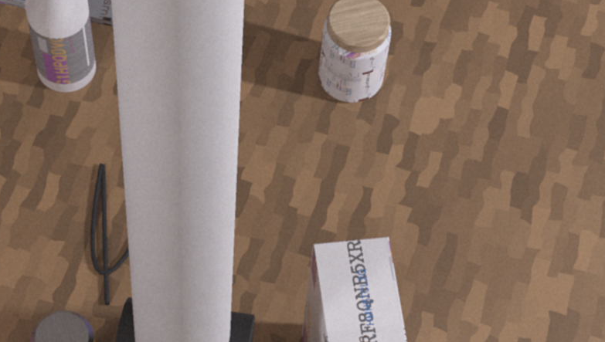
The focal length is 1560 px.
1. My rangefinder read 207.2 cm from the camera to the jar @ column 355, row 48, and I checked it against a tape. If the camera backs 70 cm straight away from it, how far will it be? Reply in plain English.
That comes to 277.2 cm.
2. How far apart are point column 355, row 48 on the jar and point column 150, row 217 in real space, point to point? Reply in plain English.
Straight line: 71.9 cm.
